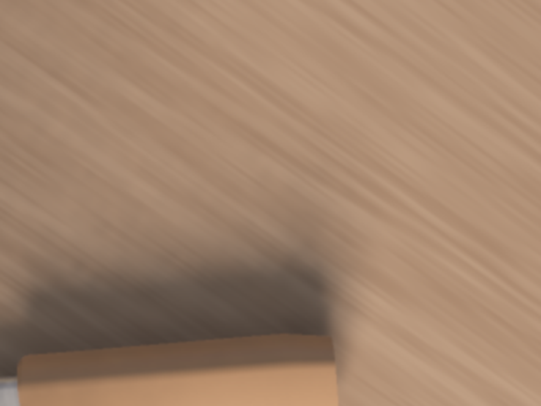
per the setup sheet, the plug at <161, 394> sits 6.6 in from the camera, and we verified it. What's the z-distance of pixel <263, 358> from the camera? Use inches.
6.6 in

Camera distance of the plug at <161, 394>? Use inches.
6.6 in

